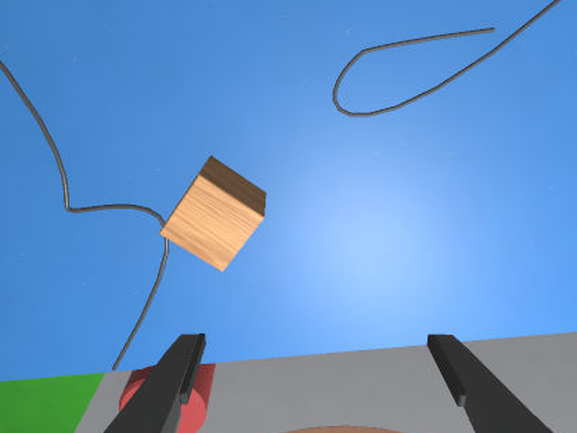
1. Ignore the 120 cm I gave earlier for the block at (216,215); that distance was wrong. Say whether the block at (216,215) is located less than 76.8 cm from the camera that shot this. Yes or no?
Yes
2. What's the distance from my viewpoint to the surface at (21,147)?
33 cm
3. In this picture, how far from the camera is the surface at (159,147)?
33.3 cm
